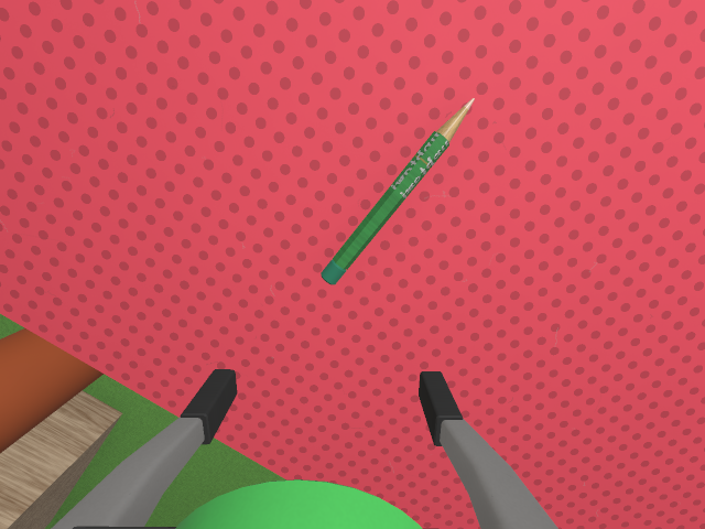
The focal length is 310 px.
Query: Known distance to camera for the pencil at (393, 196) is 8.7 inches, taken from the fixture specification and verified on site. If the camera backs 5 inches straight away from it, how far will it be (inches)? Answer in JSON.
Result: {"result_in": 13.7}
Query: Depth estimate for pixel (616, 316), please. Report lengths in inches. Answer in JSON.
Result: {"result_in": 10.1}
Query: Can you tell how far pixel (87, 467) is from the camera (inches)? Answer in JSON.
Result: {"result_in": 55.7}
